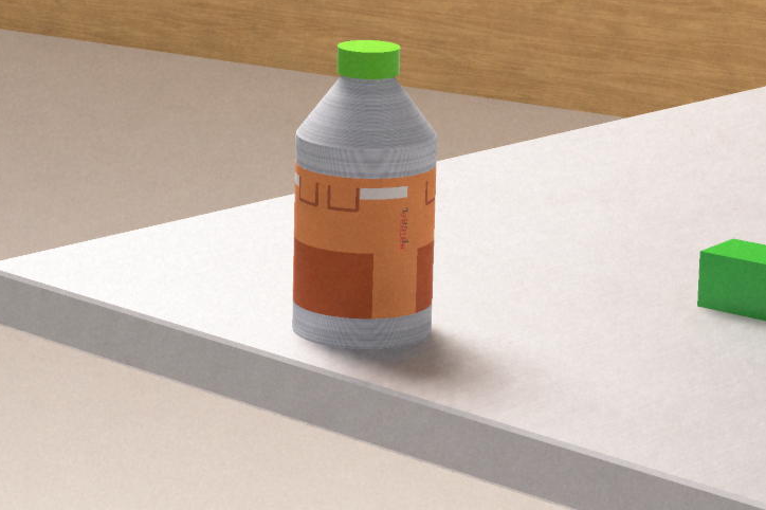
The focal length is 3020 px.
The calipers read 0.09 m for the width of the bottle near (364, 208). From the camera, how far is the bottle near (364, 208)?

That's 1.91 m.

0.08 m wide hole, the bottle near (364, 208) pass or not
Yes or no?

no

